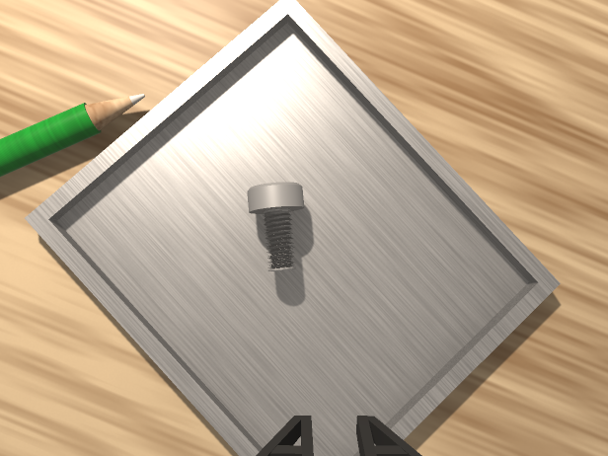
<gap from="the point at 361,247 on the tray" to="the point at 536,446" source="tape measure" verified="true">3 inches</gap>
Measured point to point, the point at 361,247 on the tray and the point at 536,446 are 3 inches apart.
